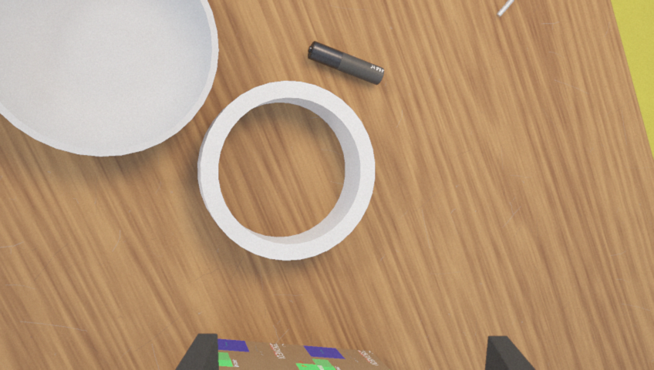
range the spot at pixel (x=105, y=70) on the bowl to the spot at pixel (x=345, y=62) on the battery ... 124 mm
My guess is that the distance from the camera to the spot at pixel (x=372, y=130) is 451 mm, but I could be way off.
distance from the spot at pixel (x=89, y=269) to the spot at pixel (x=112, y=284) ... 14 mm
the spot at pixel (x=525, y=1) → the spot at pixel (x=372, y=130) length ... 138 mm
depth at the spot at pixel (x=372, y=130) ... 294 mm
